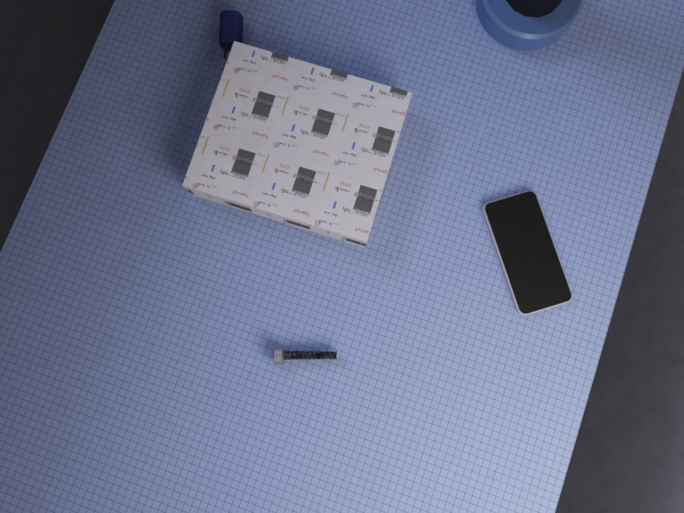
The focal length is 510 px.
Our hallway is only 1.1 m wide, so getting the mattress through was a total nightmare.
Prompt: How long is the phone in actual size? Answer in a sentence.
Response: The overall length of the phone works out to 0.146 m.

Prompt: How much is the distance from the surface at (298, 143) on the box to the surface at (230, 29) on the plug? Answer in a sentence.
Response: Between the surface at (298, 143) on the box and the surface at (230, 29) on the plug, the distance is 0.184 m.

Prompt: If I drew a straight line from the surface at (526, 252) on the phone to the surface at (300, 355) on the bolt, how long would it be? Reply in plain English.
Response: Straight-line distance, the surface at (526, 252) on the phone to the surface at (300, 355) on the bolt: 0.302 m.

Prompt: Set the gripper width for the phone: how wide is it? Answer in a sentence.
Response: The true width of the phone is 0.072 m.

